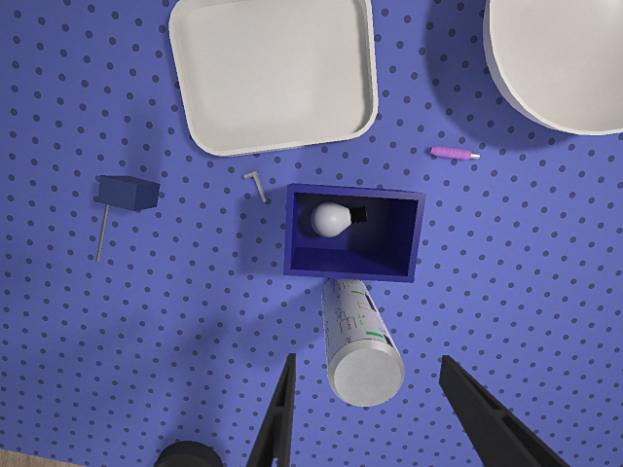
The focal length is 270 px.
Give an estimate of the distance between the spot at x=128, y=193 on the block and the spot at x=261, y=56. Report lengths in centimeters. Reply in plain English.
Going straight from the spot at x=128, y=193 on the block to the spot at x=261, y=56 covers 18 centimetres.
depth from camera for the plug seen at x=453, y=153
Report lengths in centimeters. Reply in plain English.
Along the camera's viewing axis, the plug seen at x=453, y=153 is 27 centimetres out.
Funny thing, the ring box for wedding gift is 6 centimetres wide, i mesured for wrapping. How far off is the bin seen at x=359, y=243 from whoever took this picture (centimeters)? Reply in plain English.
Relative to the camera, the bin seen at x=359, y=243 sits at a depth of 30 centimetres.
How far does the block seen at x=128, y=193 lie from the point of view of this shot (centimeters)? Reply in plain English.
The z-distance from the camera to the block seen at x=128, y=193 is 25 centimetres.
